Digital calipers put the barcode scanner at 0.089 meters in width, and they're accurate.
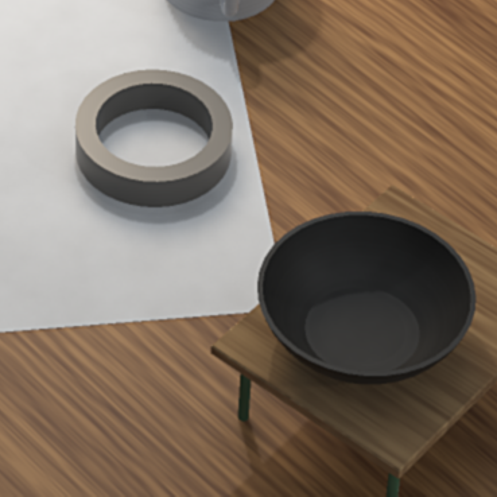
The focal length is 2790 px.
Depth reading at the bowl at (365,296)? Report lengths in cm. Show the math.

Real size ≈ 12.3 cm
Edge pixels: (259, 298), (476, 298)
Apparent size = 476 − 259 = 217 px
Distance from the camera = focal length × real size ÷ apparent size = 2790 × 12.3 ÷ 217 = 158.1 cm
